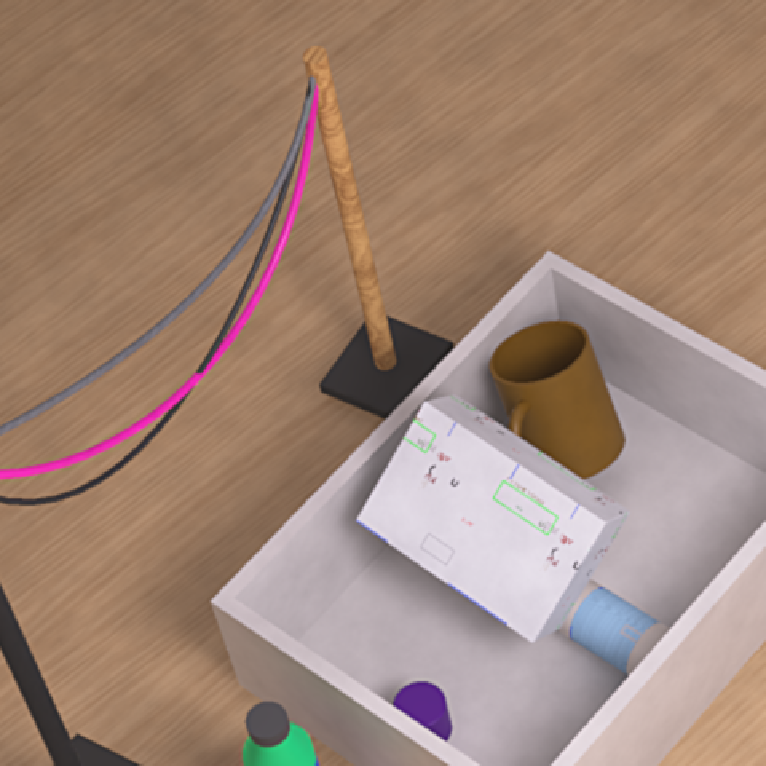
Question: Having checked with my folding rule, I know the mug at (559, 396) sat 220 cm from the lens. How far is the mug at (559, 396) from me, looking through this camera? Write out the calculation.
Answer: Depth ~ 220.0 cm (as stated)
No estimate is needed, so the answer is 220.0 cm.
